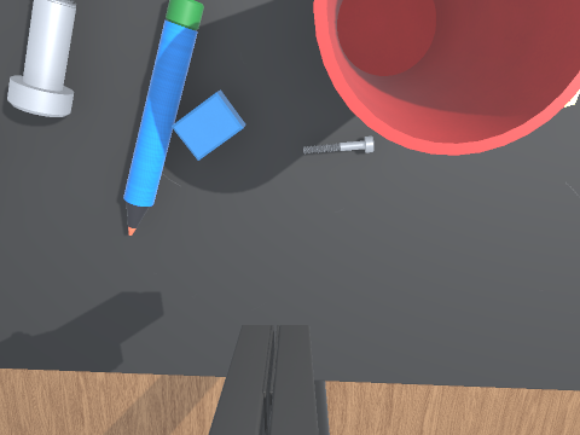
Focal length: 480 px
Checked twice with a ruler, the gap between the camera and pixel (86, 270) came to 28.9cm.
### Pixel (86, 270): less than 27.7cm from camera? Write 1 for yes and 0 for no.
0

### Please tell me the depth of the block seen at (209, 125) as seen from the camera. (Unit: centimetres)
About 24.4cm

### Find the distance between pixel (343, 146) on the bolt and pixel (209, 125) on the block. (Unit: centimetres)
About 7cm

